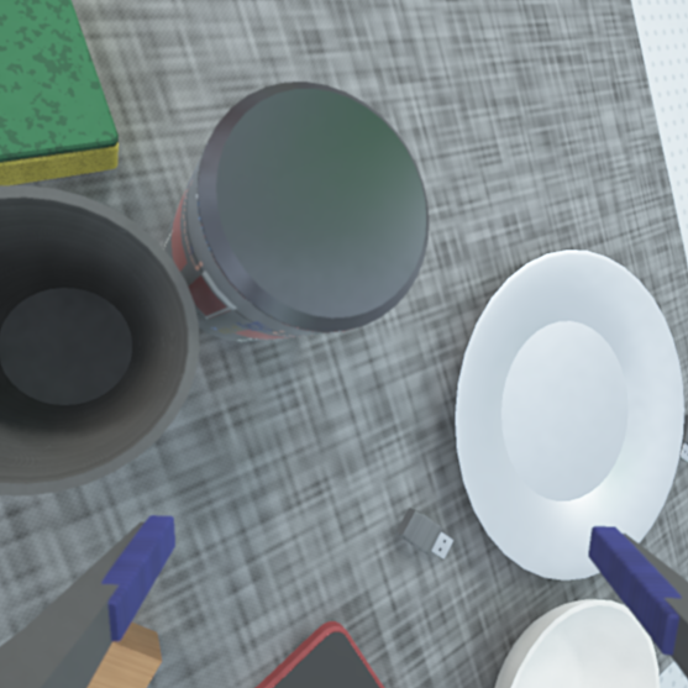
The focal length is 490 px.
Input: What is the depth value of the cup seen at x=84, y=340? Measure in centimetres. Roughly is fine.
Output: approximately 21 cm
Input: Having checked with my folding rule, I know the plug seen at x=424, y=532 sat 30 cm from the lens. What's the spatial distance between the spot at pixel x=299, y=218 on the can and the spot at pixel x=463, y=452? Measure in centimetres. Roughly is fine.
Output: approximately 21 cm
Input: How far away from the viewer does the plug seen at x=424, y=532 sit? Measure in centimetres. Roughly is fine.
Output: 30 cm
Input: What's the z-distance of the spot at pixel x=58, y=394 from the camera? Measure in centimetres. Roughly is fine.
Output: approximately 22 cm
